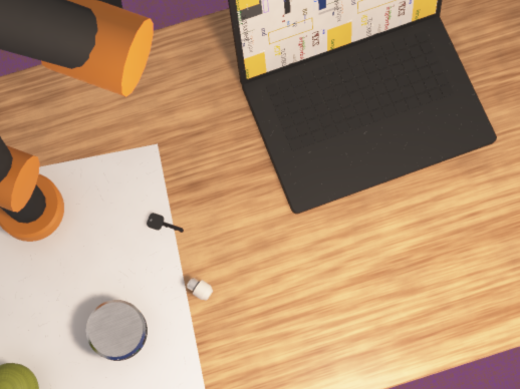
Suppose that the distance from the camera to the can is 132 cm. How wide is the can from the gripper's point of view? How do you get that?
Distance from the camera = 132.0 cm (your figure)
Edges: (86, 330), (147, 330)
Size in the image = 147 - 86 = 61 px
Focal length: about 770 px
Actual size = distance from the camera * size in the image / focal length = 132.0 * 61 / 770 = 10.5 cm
